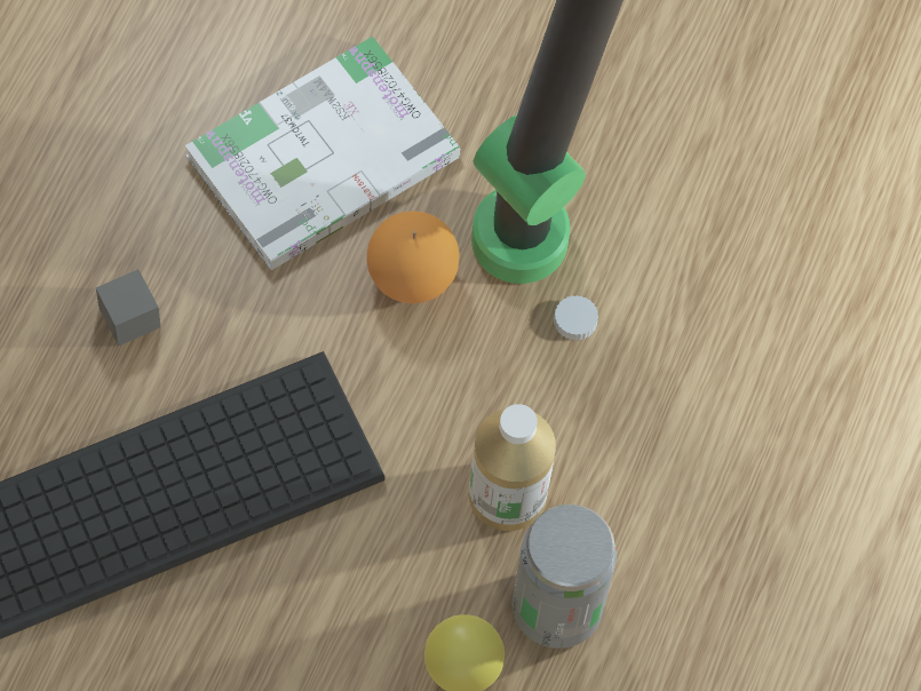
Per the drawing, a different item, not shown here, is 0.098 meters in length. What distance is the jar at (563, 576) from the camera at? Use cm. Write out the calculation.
Physical span ≈ 7.4 cm
Edges: (518, 567), (609, 585)
Span in pixels = sqrt((609 - 518)^2 + (585 - 567)^2) = 93 px
Focal length ≈ 2910 px
Depth = focal length * physical span / span in pixels = 2910 * 7.4 / 93 = 231.5 cm
